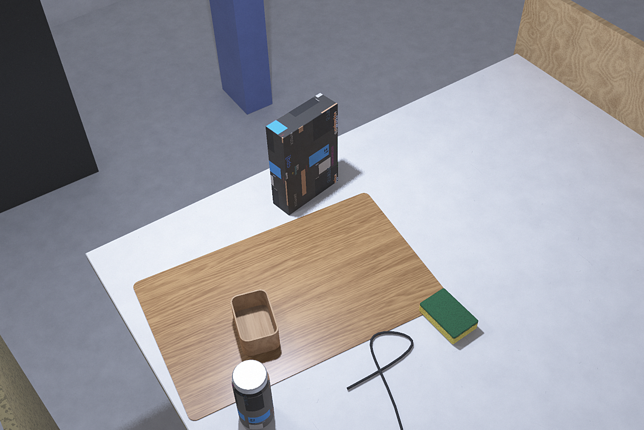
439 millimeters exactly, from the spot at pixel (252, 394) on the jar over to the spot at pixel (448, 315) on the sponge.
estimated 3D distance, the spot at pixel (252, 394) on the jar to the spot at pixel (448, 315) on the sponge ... 439 millimeters
